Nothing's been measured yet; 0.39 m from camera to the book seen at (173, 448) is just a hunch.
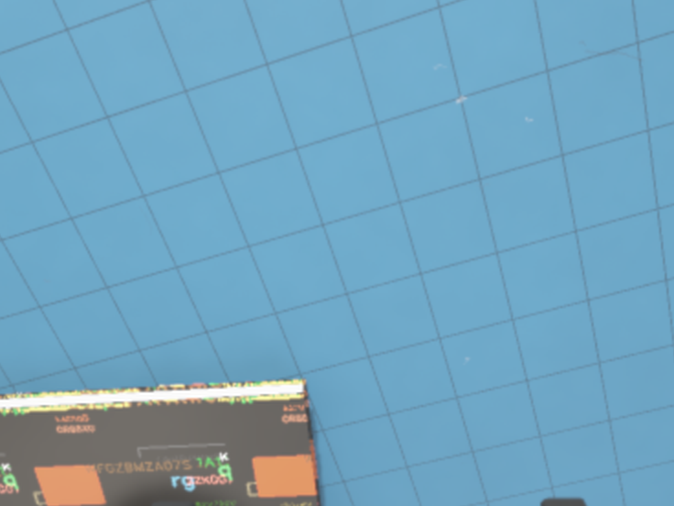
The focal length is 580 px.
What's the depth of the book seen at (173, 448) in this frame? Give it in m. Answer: 0.247
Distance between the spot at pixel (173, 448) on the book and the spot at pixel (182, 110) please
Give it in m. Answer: 0.139
